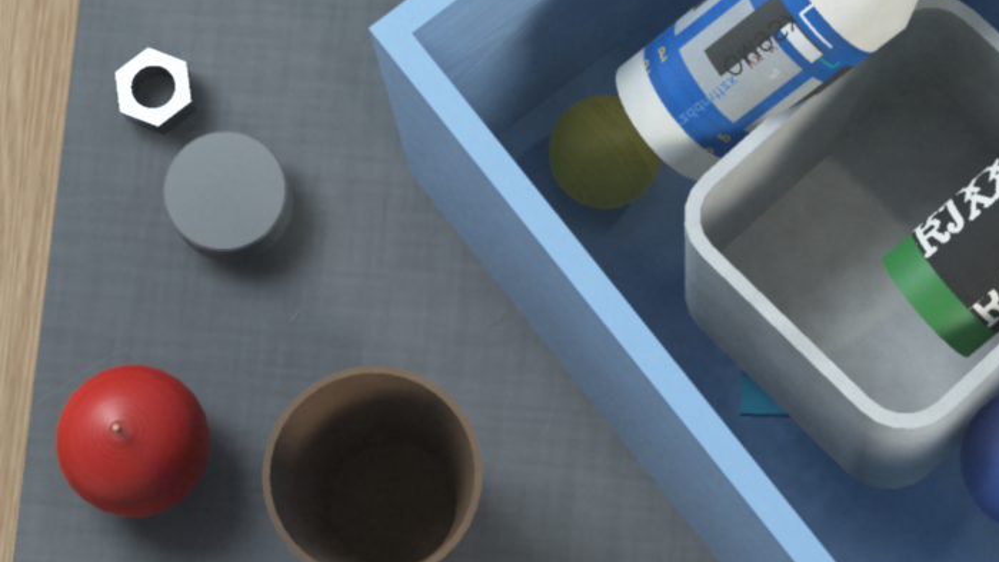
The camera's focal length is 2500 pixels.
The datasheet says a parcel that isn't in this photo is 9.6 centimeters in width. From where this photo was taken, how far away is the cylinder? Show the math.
True span ≈ 5.4 cm
Endpoints: (178, 230), (279, 162)
Apparent span = sqrt((279 - 178)^2 + (230 - 162)^2) = 122 px
Depth = focal length * true span / apparent span = 2500 * 5.4 / 122 = 110.7 cm
